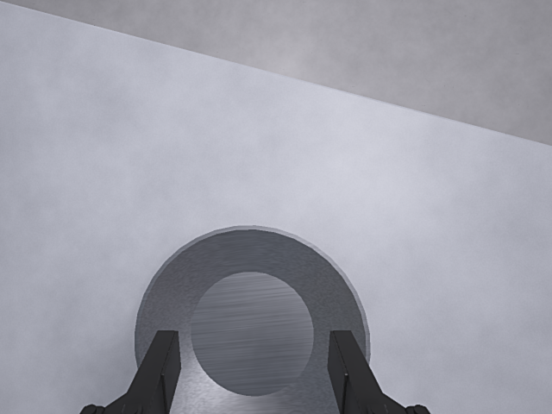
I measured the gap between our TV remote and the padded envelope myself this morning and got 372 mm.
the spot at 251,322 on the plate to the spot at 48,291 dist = 169 mm
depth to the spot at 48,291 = 267 mm
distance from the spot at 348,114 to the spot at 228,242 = 135 mm
